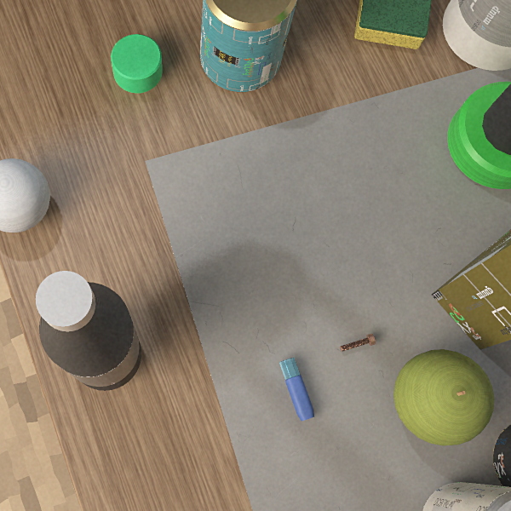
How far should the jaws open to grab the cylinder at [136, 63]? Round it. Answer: 4 centimetres
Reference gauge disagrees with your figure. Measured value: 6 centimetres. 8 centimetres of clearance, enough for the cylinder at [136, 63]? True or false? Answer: True
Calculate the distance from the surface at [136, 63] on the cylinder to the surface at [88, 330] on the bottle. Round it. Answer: 43 centimetres
